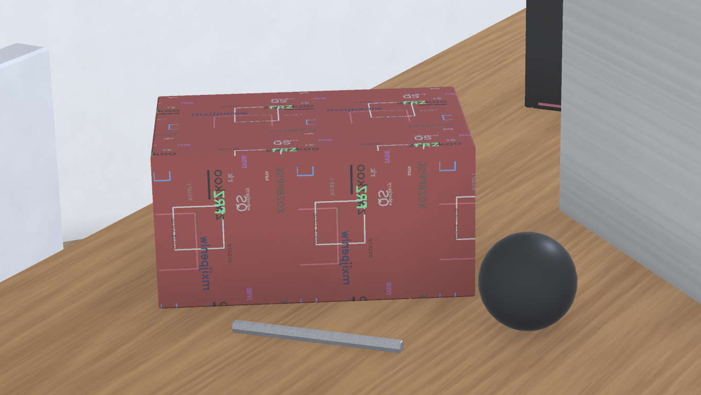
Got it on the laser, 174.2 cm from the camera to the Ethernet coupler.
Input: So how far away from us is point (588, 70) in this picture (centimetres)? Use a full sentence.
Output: In camera coordinates, point (588, 70) has a depth of 88.5 cm.
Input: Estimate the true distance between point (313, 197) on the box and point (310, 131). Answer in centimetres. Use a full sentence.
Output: As the crow flies, point (313, 197) on the box to point (310, 131) is 3.2 cm.
